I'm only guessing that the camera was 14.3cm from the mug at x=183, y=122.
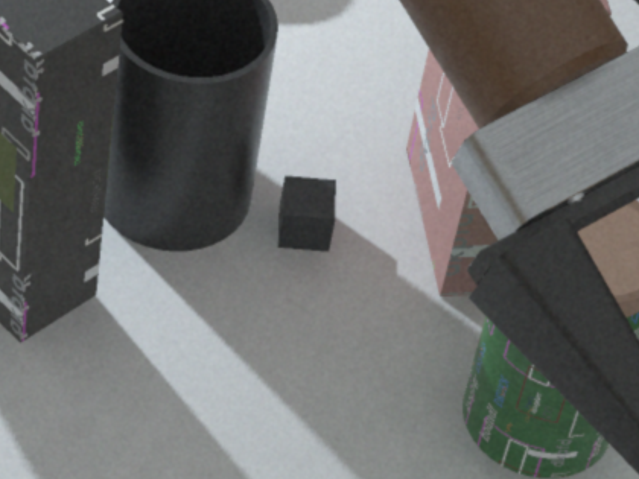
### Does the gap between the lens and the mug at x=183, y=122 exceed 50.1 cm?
yes

